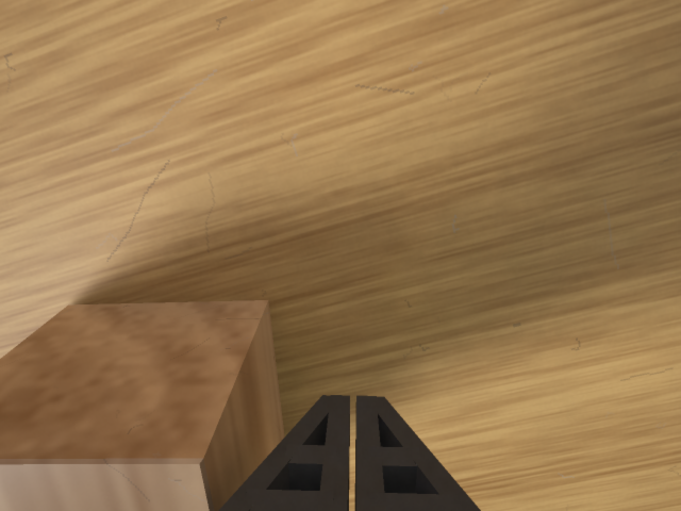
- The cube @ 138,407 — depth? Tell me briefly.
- I'd estimate 6.5 centimeters.
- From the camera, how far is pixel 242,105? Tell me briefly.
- Looks like 8.1 centimeters.
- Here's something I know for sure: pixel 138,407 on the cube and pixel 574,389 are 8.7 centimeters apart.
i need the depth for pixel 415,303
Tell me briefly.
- It's 9.4 centimeters away.
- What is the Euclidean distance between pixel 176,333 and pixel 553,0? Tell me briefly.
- It comes to 8.5 centimeters.
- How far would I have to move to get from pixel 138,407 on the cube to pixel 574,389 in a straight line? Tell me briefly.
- Straight line: 8.7 centimeters.
